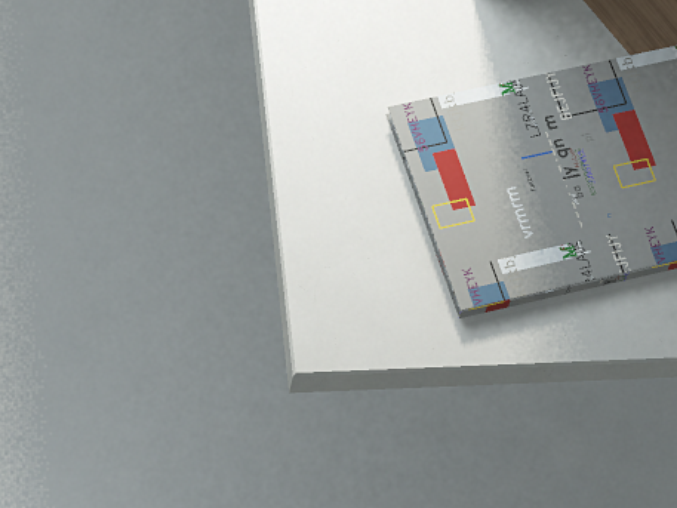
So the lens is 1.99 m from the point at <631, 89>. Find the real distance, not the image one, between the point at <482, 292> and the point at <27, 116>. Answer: ~0.73 m
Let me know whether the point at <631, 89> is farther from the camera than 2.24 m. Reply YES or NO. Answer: NO
